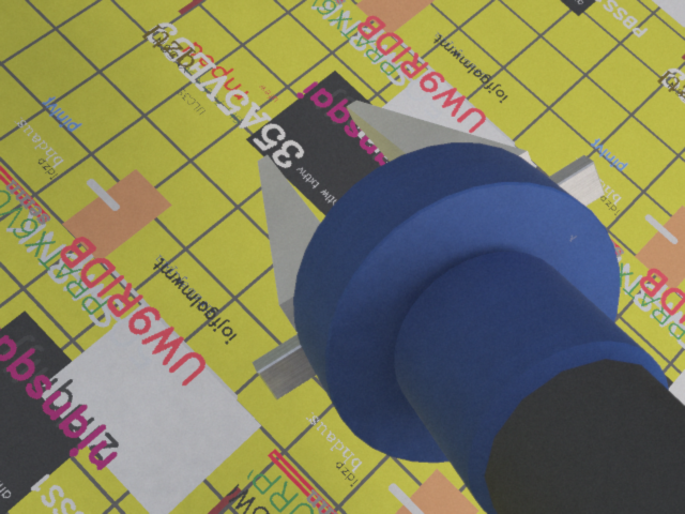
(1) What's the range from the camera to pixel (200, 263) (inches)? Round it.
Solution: Relative to the camera, pixel (200, 263) sits at a depth of 19 inches.
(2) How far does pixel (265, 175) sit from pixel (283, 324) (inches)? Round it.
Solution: The direct distance between pixel (283, 324) and pixel (265, 175) works out to 6 inches.
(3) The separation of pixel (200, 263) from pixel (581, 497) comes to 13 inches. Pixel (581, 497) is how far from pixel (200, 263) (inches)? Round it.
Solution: Measured point to point, pixel (200, 263) and pixel (581, 497) are 13 inches apart.
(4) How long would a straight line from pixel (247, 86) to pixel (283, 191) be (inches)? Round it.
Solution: The direct distance between pixel (247, 86) and pixel (283, 191) works out to 8 inches.
